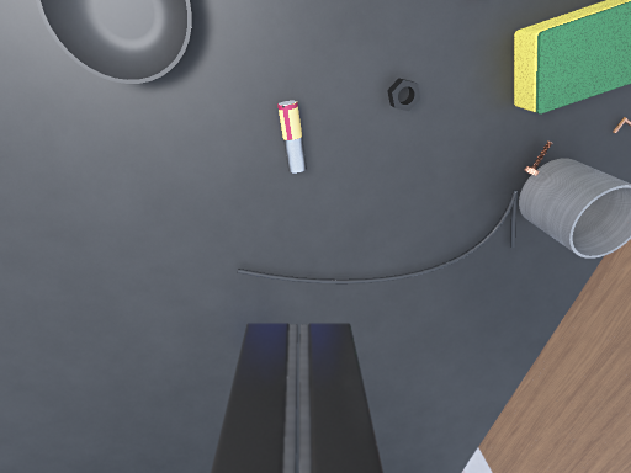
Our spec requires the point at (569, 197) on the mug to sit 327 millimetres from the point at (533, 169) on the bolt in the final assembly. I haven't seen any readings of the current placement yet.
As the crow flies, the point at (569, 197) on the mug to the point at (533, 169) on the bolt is 52 millimetres.
